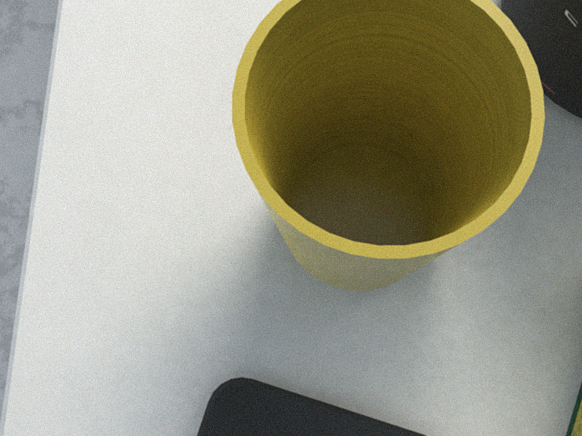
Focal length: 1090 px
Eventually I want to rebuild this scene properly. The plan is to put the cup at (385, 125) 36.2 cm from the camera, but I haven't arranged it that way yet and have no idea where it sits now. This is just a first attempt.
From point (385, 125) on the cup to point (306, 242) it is 9 cm.
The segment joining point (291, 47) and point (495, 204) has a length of 6.7 cm.
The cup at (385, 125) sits 33.9 cm from the camera.
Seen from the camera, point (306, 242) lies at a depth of 26 cm.
